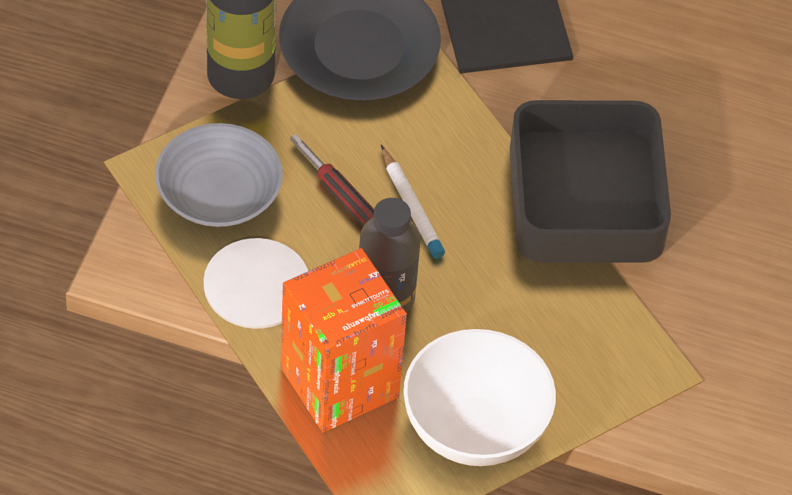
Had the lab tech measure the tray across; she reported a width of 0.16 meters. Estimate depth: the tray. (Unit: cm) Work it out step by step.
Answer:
True span = 16.0 cm (from the question)
Edges: (512, 181), (667, 181)
Apparent span = 667 − 512 = 155 px
Focal length ≈ 2870 px
Distance from the camera = focal length × true span ÷ apparent span = 2870 × 16.0 ÷ 155 = 296.3 cm
